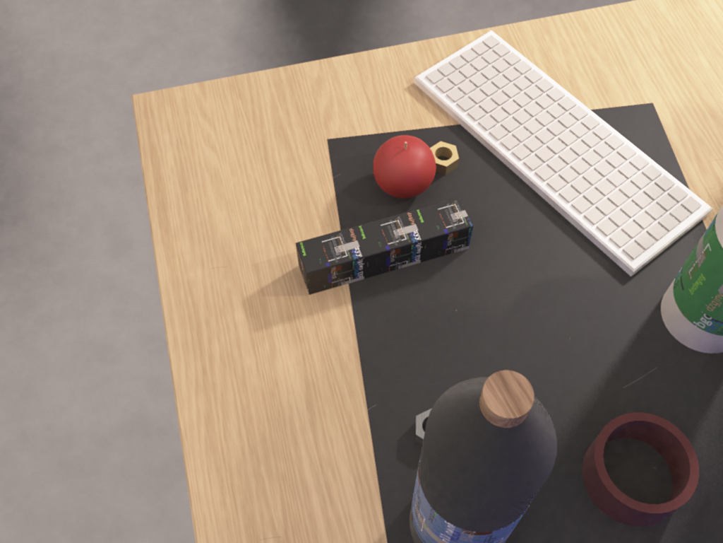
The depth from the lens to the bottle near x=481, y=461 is 503 mm.
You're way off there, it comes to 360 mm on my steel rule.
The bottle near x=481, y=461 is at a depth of 360 mm.
